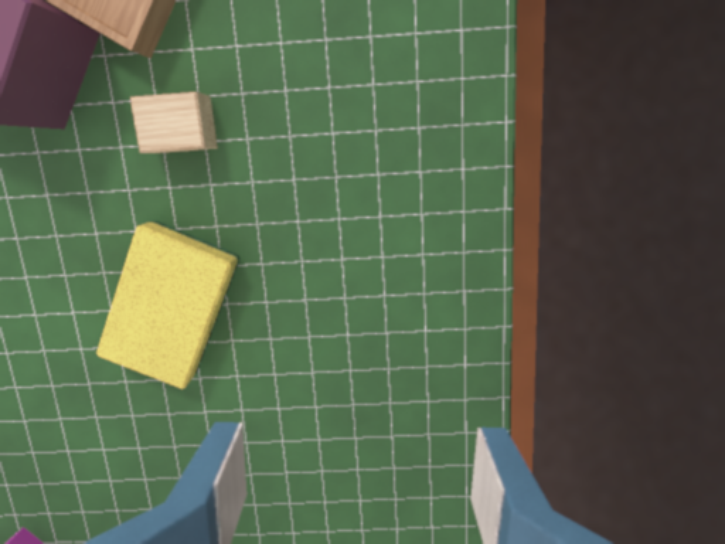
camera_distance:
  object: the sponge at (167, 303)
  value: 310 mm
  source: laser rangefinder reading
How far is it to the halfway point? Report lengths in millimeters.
155 mm
